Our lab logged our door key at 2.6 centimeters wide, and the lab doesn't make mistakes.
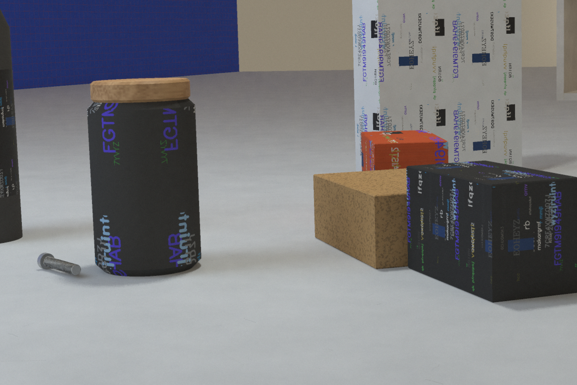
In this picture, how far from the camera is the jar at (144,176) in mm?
832

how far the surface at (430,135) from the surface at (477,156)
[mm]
253

